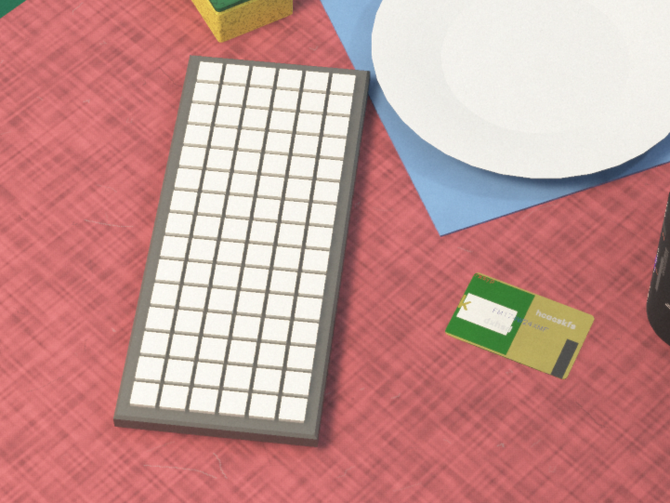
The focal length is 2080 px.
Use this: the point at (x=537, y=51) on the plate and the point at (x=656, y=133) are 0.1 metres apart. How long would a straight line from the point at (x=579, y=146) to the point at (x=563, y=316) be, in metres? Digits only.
0.1
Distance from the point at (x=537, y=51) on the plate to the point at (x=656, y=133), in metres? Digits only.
0.1
